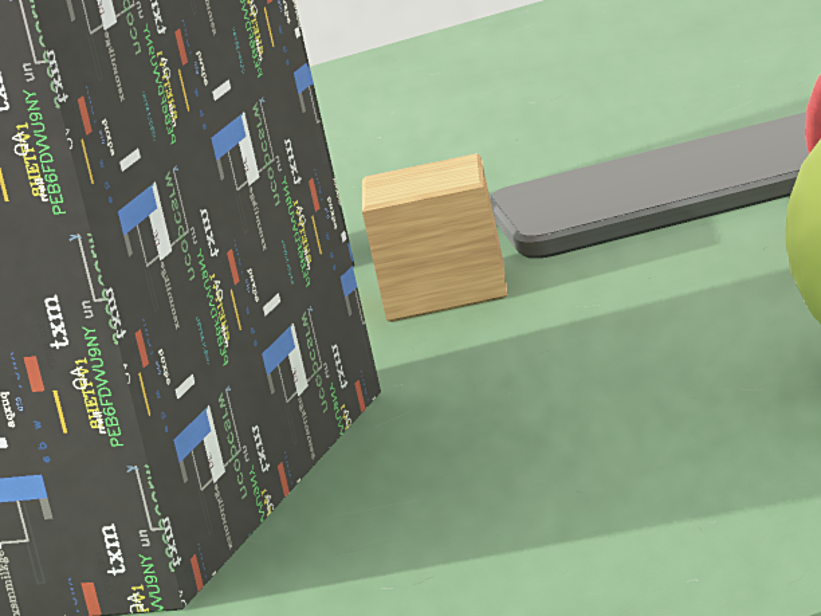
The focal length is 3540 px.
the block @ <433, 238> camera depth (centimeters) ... 116
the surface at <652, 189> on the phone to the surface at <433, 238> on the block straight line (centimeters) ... 10
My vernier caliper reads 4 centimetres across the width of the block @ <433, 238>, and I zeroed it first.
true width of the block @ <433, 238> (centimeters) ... 4
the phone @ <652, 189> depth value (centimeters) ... 119
